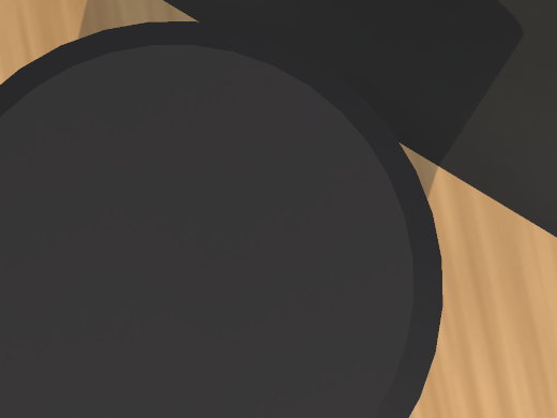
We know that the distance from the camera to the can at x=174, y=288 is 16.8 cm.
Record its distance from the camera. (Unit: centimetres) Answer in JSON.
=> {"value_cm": 16.8}
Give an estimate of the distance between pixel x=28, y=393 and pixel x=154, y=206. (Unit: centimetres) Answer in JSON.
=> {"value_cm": 2}
